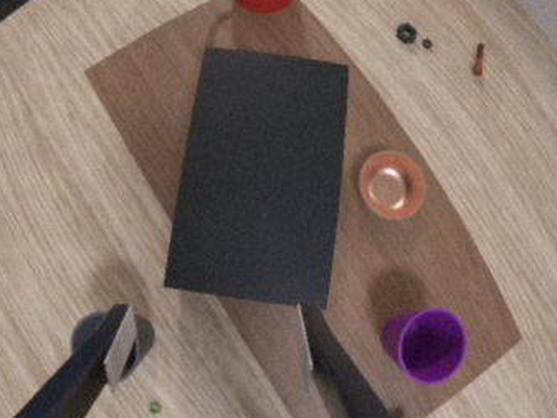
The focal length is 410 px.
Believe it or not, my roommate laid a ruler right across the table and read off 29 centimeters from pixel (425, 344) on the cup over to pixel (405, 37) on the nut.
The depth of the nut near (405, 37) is 38 centimeters.
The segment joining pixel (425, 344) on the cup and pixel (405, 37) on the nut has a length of 29 centimeters.
